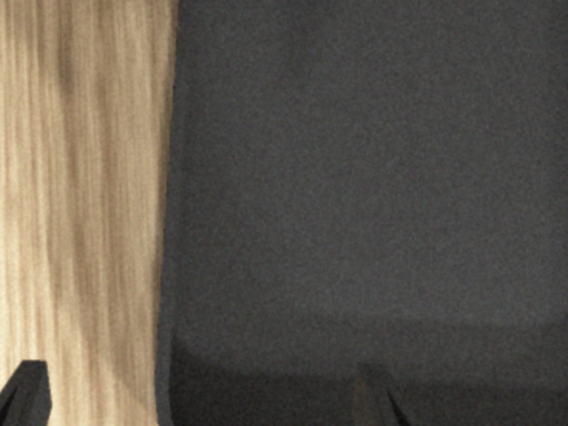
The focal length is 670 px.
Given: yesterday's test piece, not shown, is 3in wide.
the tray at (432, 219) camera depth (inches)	9.1
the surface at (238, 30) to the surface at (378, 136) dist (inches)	2.3
